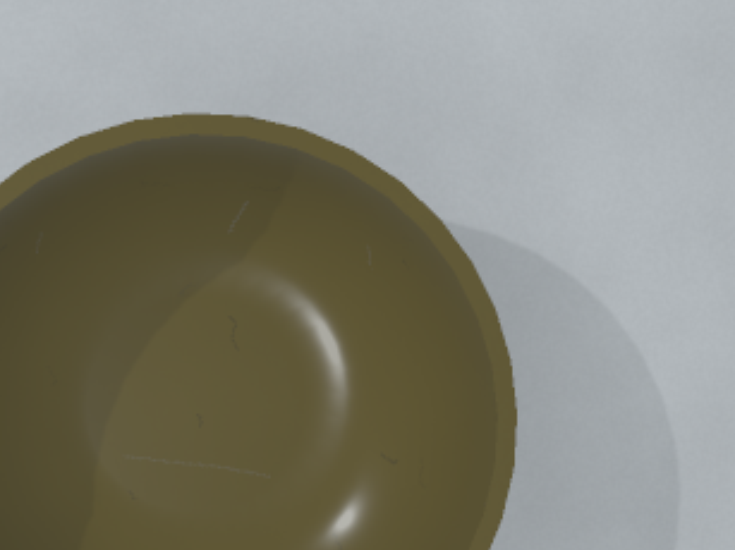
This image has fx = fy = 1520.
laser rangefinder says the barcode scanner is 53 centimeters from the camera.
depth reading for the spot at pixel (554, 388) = 25.9 centimeters.
